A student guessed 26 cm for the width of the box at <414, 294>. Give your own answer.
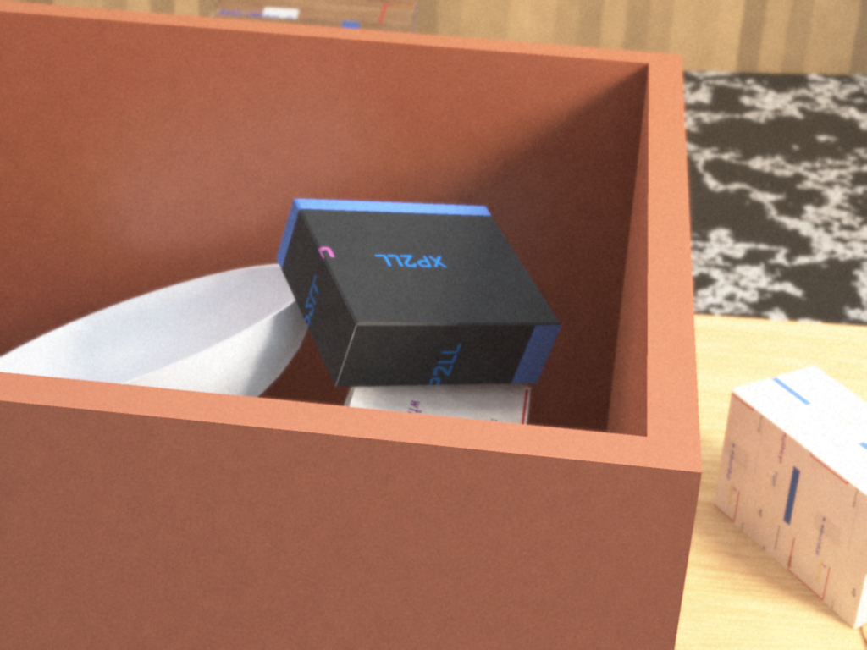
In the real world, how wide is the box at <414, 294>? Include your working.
Depth: about 57.5 cm
Opposite edges: (292, 292), (540, 292)
Apparent size = 540 - 292 = 248 px
Focal length: about 1550 px
True size = depth * apparent size / focal length = 57.5 * 248 / 1550 = 9.2 cm
